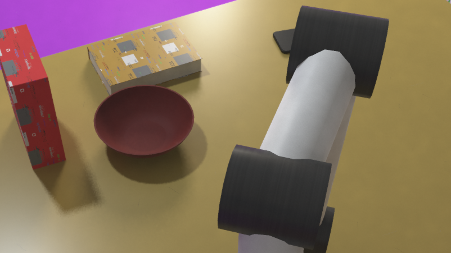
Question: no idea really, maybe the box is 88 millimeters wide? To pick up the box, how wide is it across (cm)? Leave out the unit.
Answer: 6.6

